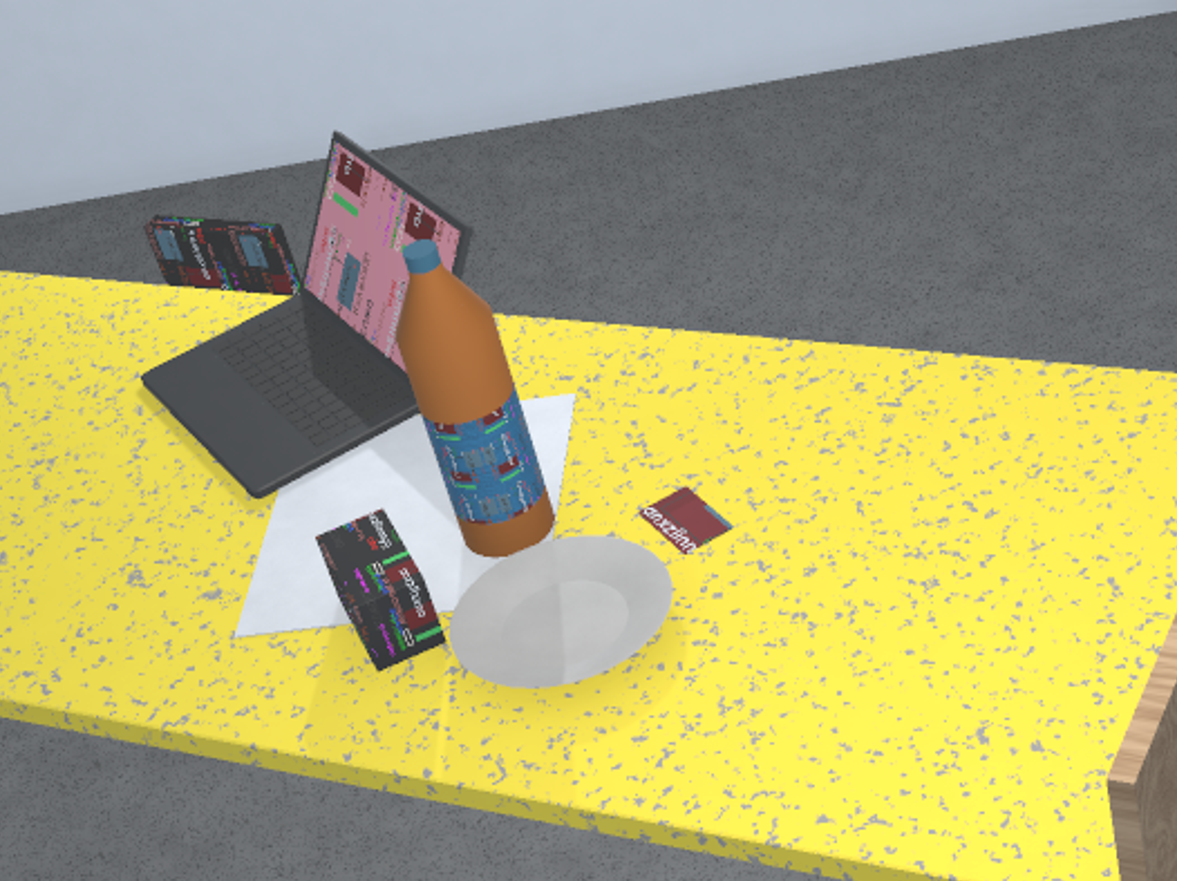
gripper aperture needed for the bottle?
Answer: Around 0.09 m
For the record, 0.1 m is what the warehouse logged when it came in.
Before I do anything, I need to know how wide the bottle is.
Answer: 0.1 m
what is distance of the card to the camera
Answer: Around 2.63 m
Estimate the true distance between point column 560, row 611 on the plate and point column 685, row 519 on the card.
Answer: Around 0.18 m
